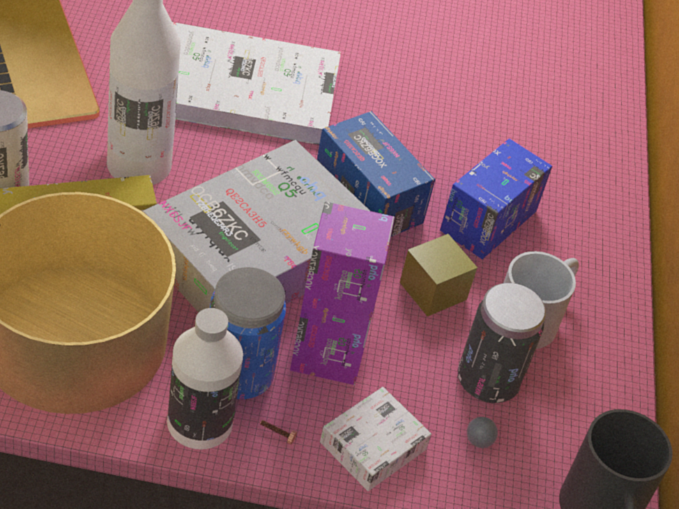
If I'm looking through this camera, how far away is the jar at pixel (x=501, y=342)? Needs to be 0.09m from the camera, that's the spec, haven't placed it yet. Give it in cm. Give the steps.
True size ~ 13.1 cm
Endpoints: (483, 400), (521, 285)
Size in the image = sqrt((521 - 483)**2 + (400 - 285)**2) = 121 px
Focal length ~ 1380 px
Distance from the camera = focal length * true size / size in the image = 1380 * 13.1 / 121 = 149.4 cm
